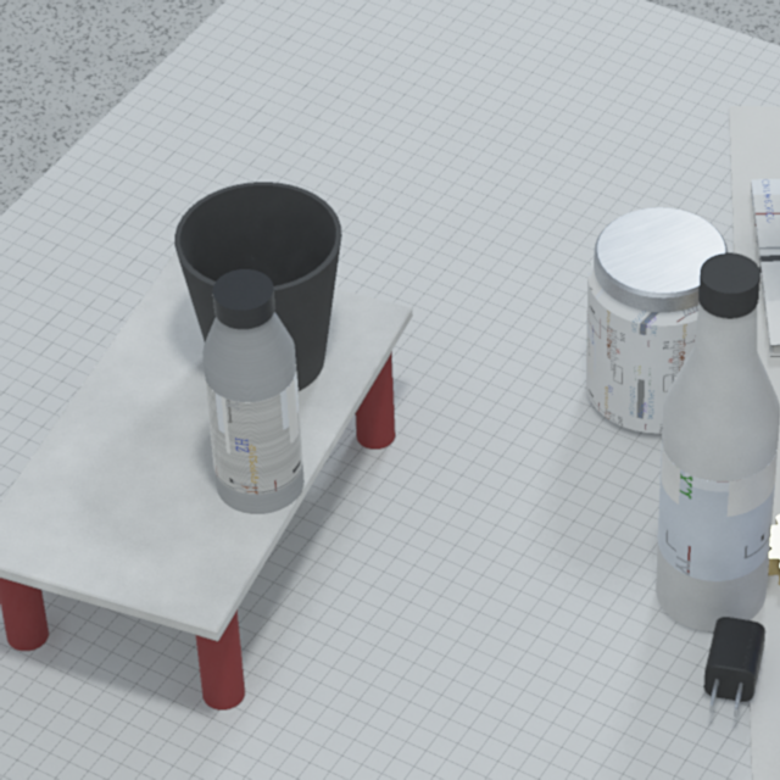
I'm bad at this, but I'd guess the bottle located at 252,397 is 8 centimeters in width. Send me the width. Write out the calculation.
Depth ≈ 154.7 cm
Endpoints: (207, 395), (297, 388)
Apparent span = √((297 − 207)² + (395 − 388)²) = 90 px
Focal length ≈ 3080 px
True span = depth × apparent span ÷ focal length = 154.7 × 90 ÷ 3080 = 4.5 cm
